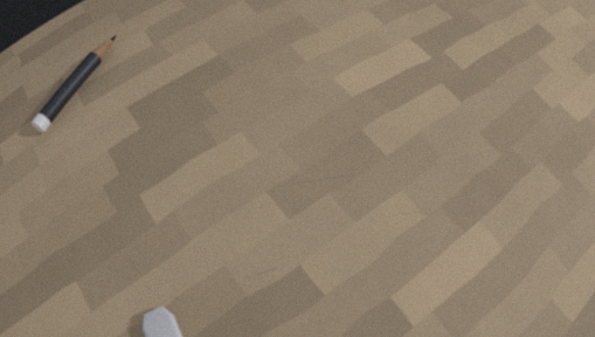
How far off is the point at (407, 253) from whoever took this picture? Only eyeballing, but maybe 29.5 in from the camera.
8.8 in.
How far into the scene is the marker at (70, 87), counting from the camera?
10.6 in.
